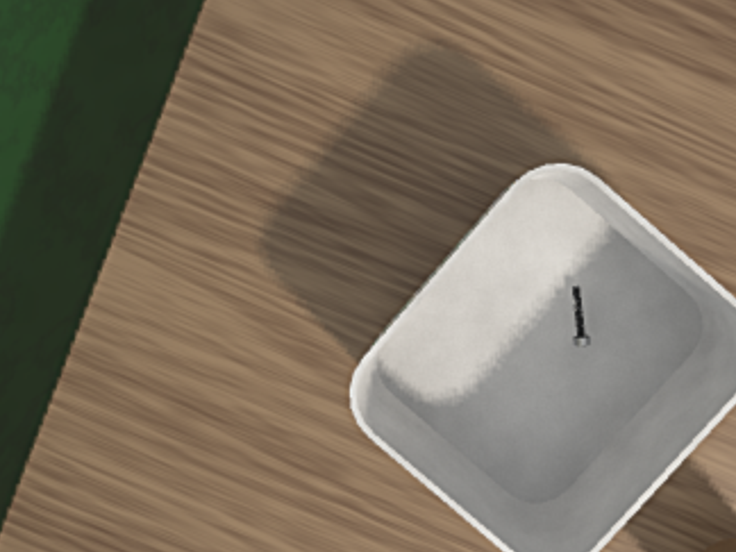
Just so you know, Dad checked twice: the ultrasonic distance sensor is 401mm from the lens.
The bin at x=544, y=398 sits 319mm from the camera.
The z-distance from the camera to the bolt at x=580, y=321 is 309mm.
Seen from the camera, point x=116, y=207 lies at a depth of 582mm.
